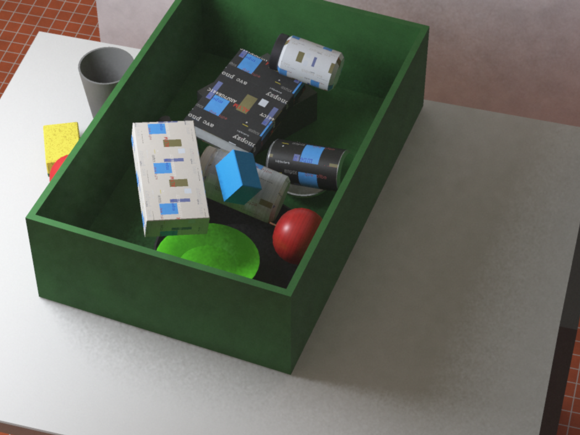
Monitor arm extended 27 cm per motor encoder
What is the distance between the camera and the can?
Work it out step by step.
Actual span ≈ 6.5 cm
Endpoints: (305, 186), (312, 144)
Apparent span = √((312 − 305)² + (186 − 144)²) = 43 px
Focal length ≈ 1630 px
Distance = focal length × actual span / apparent span = 1630 × 6.5 / 43 = 246.4 cm
